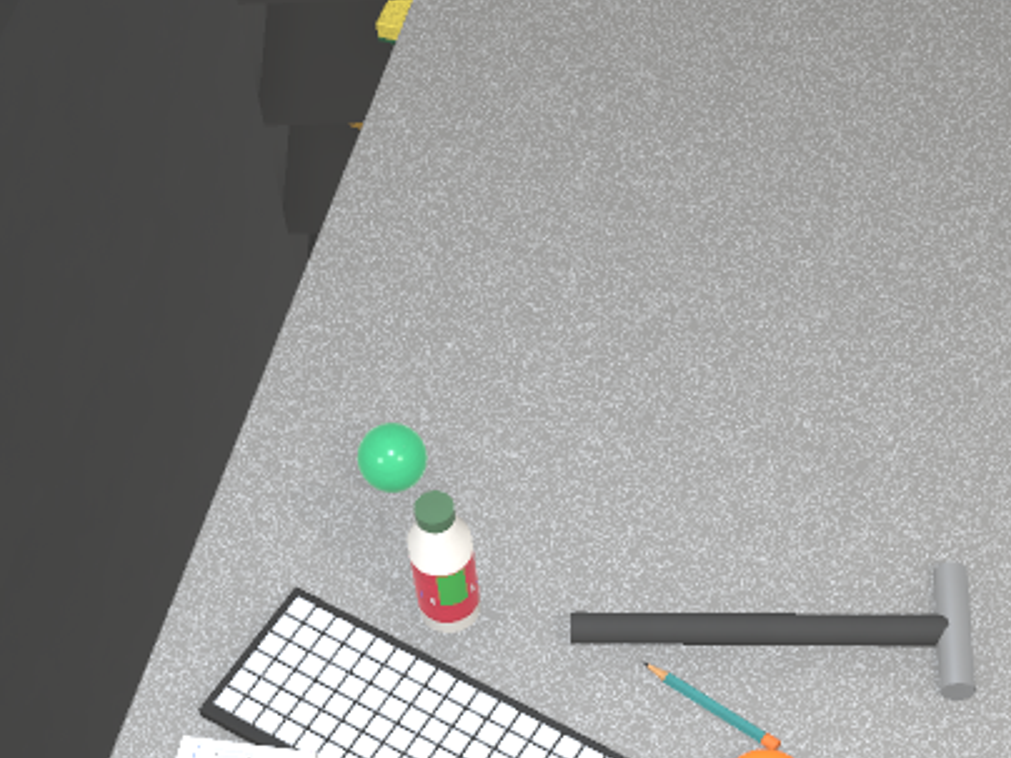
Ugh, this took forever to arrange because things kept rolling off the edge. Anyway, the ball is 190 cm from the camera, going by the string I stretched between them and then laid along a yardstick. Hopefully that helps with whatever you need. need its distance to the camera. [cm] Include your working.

Depth ~ 190.0 cm (your figure)
There's nothing to calculate: the depth is 190.0 cm.
